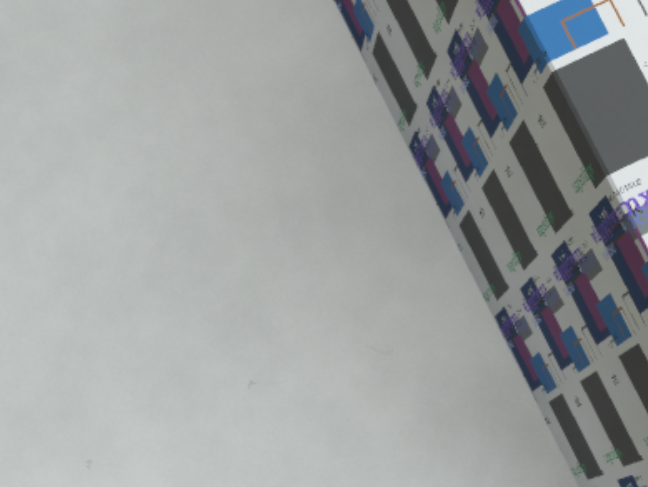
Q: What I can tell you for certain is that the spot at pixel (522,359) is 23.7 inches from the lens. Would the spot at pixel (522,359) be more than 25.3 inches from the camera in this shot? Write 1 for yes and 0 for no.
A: 0
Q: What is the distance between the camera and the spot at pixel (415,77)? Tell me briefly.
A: It's 22.2 inches away.
